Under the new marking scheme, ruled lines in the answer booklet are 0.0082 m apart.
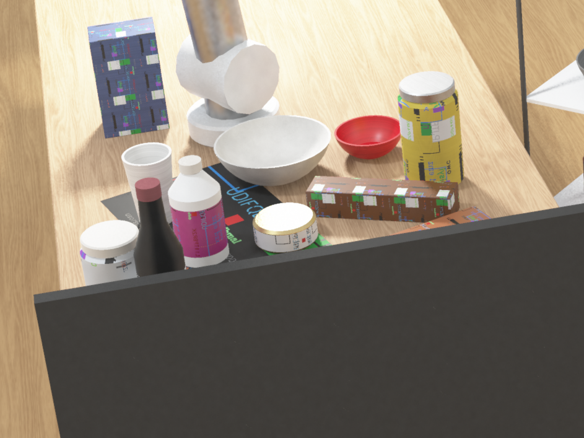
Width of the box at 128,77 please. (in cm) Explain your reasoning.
Distance from the camera ≈ 298.4 cm
Opposite edges: (95, 82), (161, 72)
Size in pixels = √((161 - 95)² + (82 - 72)²) = 67 px
Focal length ≈ 2000 px
Physical size = distance from the camera × size in pixels / focal length = 298.4 × 67 / 2000 = 10.0 cm
